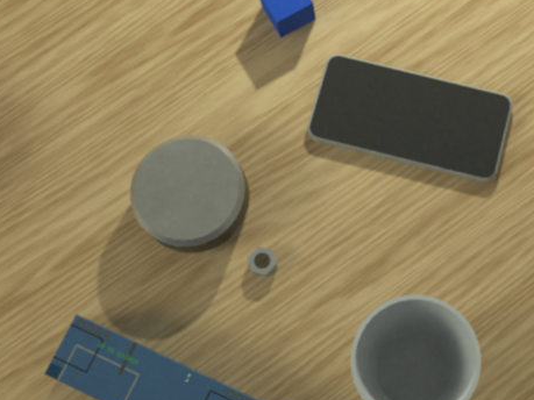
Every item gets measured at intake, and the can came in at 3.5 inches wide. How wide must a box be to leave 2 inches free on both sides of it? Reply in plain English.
That would be 7.5 inches.
